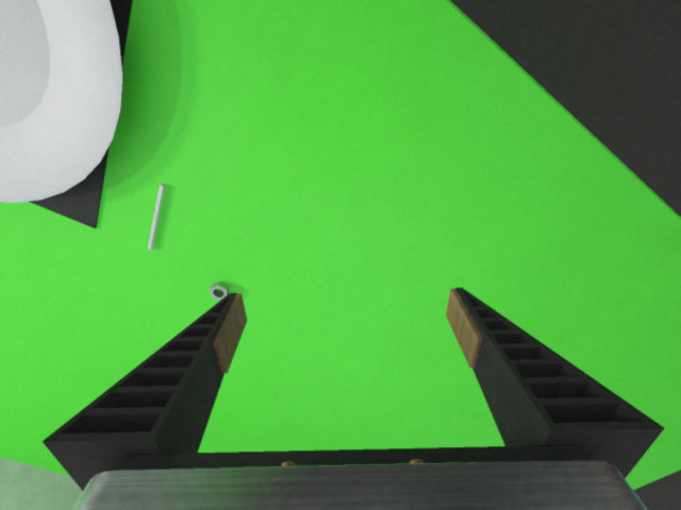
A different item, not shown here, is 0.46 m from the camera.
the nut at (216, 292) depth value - 0.31 m
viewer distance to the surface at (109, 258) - 0.3 m
